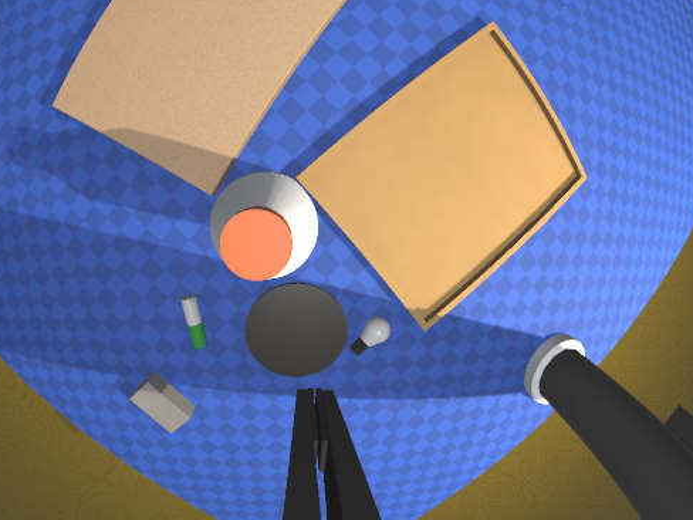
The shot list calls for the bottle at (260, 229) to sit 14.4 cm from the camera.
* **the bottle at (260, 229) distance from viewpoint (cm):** 14.2
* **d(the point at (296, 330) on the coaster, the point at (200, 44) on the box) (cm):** 26.4
